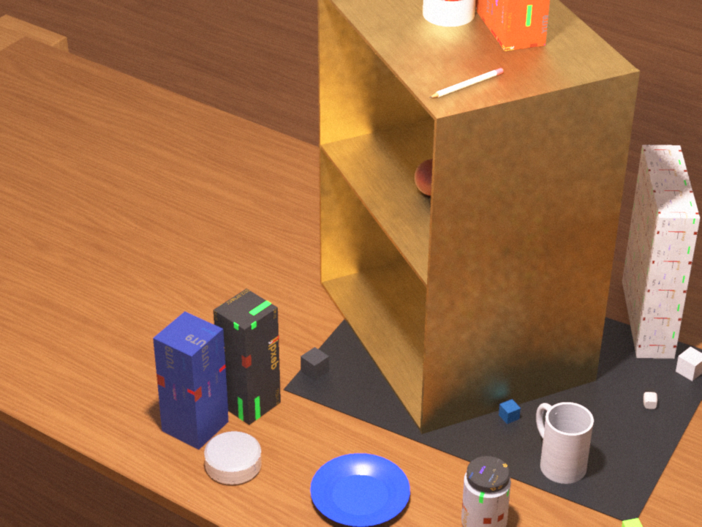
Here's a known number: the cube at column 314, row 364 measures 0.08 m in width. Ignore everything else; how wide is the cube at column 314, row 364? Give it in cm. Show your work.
Real span = 8.0 cm (your figure)
So the width is 8.0 cm.
